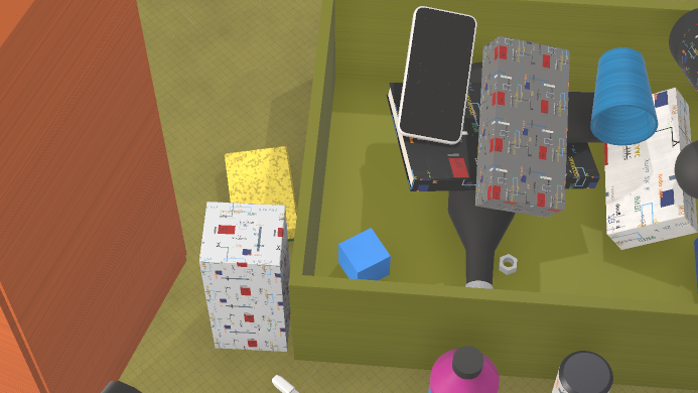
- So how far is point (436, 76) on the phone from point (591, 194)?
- about 0.25 m
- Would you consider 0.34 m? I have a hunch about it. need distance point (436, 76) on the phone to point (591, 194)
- about 0.25 m
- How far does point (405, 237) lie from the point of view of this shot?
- about 1.55 m
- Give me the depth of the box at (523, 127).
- about 1.41 m
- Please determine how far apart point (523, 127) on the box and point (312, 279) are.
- about 0.28 m
